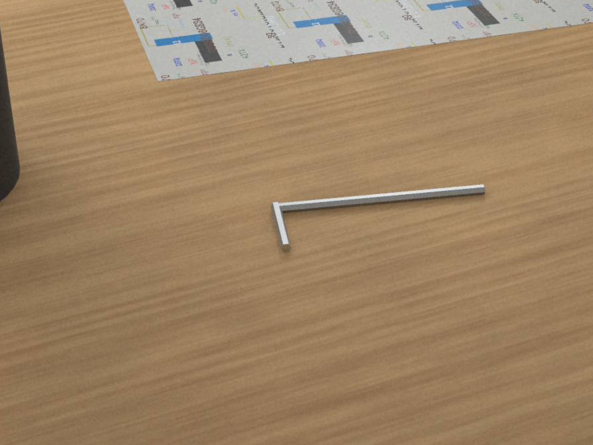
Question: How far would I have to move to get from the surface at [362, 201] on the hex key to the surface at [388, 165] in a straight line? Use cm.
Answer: 3.5 cm.

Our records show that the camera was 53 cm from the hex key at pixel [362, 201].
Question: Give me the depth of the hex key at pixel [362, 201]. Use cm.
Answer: 53 cm.

